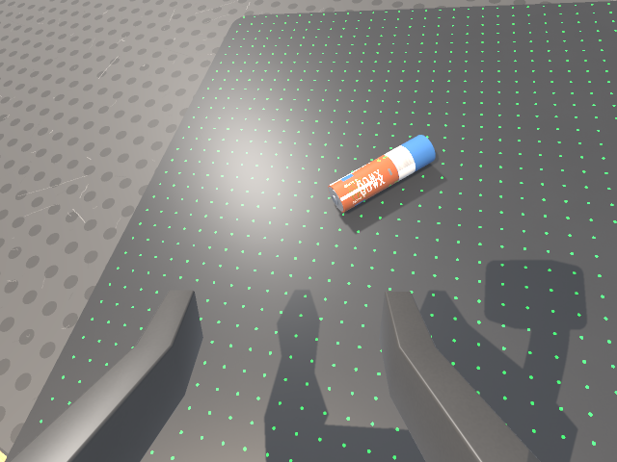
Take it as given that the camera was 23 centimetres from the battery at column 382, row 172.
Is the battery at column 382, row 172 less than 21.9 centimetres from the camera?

No.

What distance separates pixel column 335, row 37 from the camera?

It's 33.3 centimetres away.

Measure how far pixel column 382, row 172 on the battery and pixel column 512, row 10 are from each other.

20.1 centimetres

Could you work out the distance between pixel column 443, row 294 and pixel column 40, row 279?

24.3 centimetres

